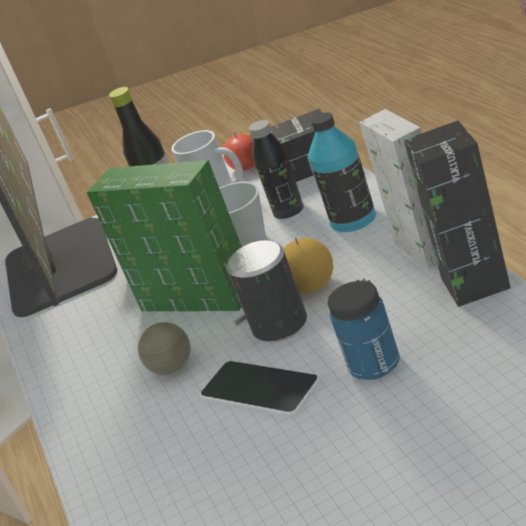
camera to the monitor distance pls About 1.452 m.
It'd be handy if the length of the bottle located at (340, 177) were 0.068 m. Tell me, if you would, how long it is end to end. About 0.174 m.
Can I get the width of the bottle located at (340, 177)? About 0.065 m.
